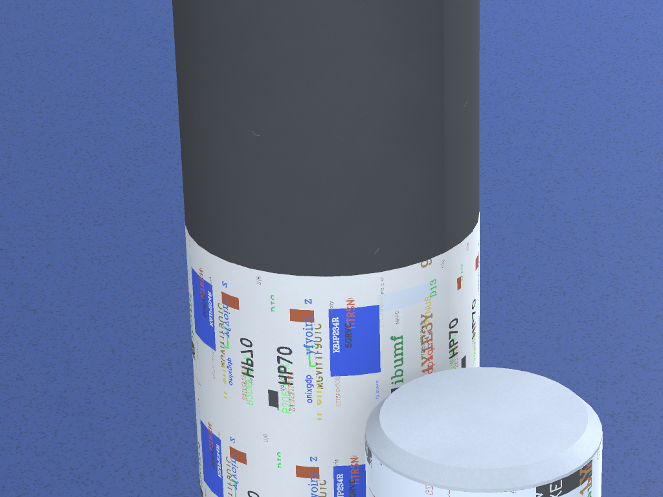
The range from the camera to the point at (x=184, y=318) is 96.1 cm.
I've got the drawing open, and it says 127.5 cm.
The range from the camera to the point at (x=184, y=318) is 127.5 cm.
